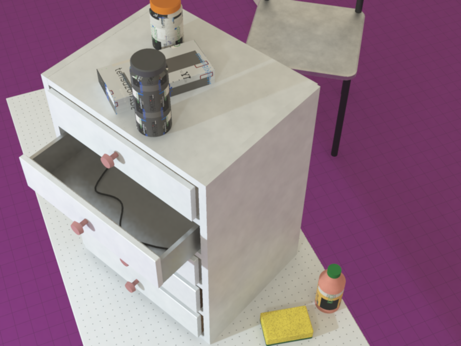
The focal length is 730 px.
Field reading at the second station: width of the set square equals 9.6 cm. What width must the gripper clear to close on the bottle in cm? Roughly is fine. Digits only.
6
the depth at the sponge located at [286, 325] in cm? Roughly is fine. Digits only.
159
